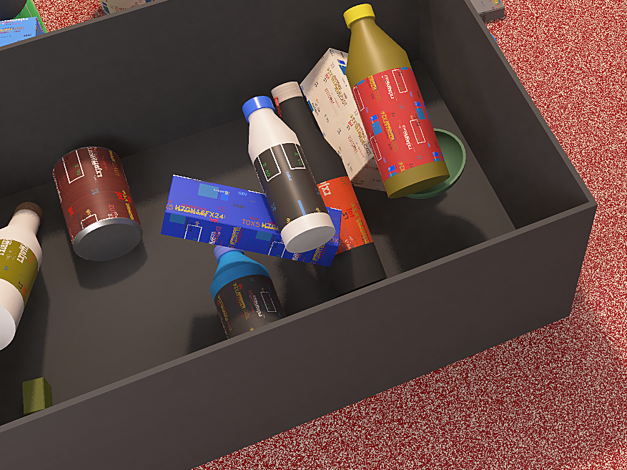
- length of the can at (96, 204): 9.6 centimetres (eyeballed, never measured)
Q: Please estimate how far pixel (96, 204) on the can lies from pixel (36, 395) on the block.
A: approx. 20.6 centimetres
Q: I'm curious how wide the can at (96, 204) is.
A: approx. 7.1 centimetres
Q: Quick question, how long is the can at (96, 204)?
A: approx. 12.6 centimetres
